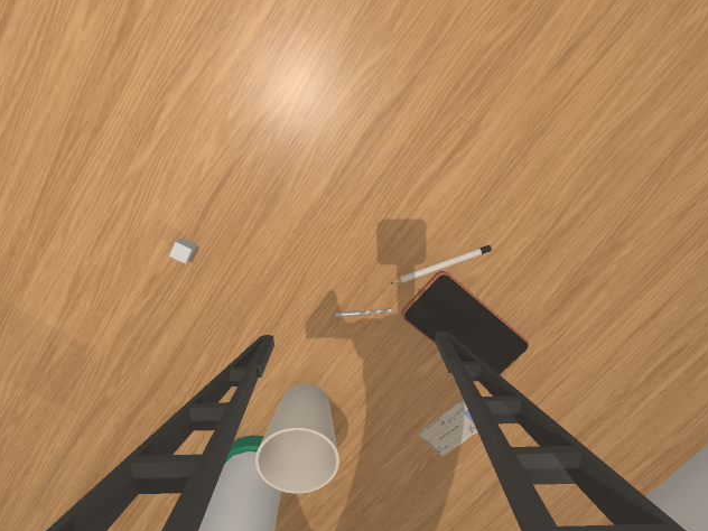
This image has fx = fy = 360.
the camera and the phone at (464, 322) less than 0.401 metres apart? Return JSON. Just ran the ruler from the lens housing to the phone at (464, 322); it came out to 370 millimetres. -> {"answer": true}
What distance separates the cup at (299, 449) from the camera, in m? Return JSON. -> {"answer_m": 0.376}
